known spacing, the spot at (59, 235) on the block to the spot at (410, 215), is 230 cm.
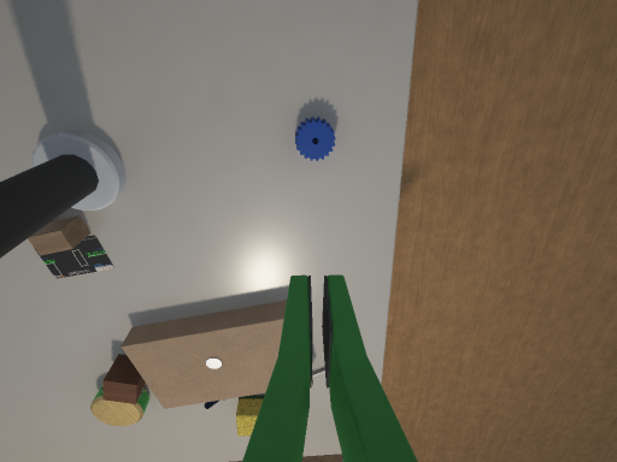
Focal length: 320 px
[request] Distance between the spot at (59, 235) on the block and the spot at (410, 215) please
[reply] 230 cm
